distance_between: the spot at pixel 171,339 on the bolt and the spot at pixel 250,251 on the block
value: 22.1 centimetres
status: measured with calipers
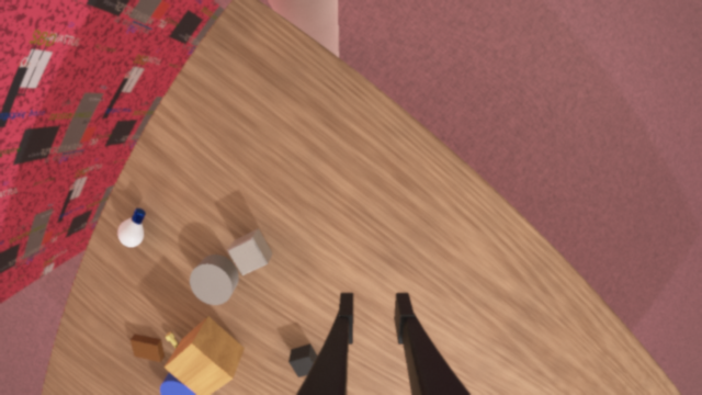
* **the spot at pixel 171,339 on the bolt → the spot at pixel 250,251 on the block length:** 22.1 centimetres
